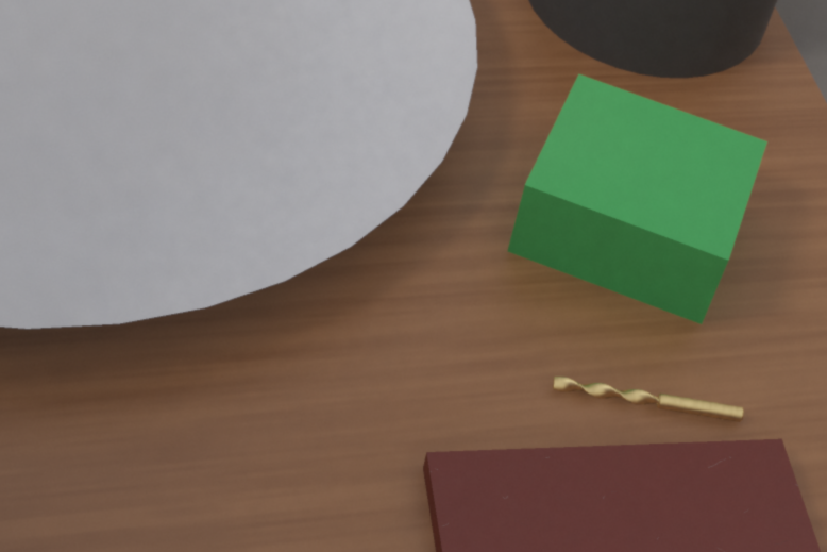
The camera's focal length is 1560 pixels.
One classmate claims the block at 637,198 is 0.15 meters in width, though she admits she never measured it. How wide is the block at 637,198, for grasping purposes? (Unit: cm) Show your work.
Distance from the camera ~ 43.7 cm
Opposite edges: (538, 159), (736, 233)
Size in the image = sqrt((736 - 538)**2 + (233 - 159)**2) = 211 px
Real size = distance from the camera * size in the image / focal length = 43.7 * 211 / 1560 = 5.9 cm
